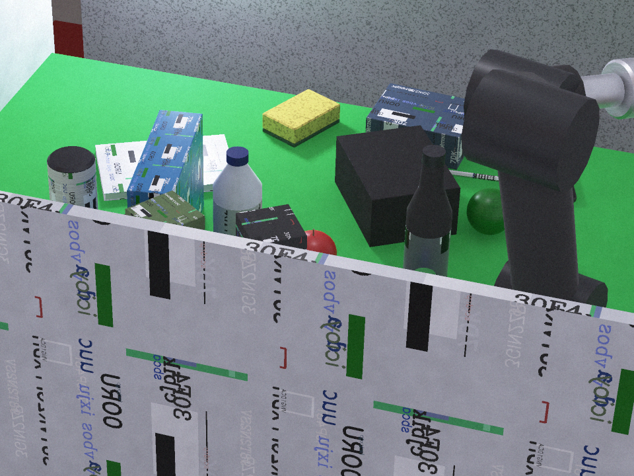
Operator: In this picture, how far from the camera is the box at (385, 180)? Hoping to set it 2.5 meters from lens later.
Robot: Around 2.44 meters.
